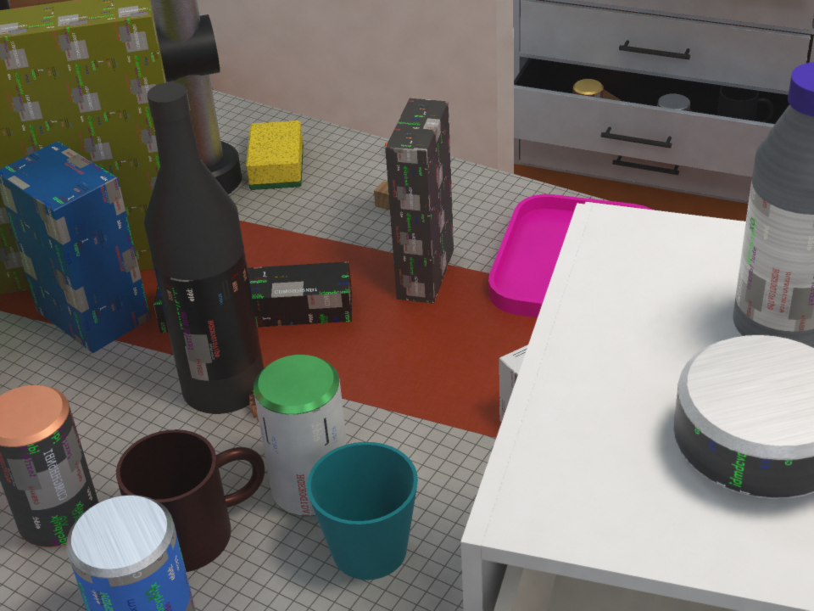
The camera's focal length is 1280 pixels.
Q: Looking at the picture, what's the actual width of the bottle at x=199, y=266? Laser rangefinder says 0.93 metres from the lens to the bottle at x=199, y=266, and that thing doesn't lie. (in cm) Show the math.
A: Depth ~ 93.0 cm (as stated)
Edge pixels: (152, 257), (241, 237)
Apparent size = sqrt((241 - 152)**2 + (257 - 237)**2) = 91 px
True size = depth * apparent size / focal length = 93.0 * 91 / 1280 = 6.6 cm
